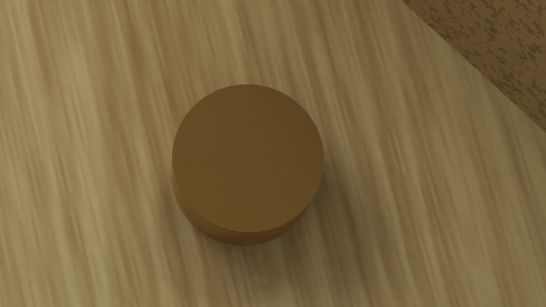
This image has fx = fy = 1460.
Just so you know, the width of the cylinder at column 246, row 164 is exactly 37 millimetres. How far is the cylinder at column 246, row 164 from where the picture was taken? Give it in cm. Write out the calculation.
True size = 3.7 cm (given)
Opposite edges: (171, 164), (323, 164)
Size in the image = 323 - 171 = 152 px
Distance from the camera = focal length * true size / size in the image = 1460 * 3.7 / 152 = 35.5 cm
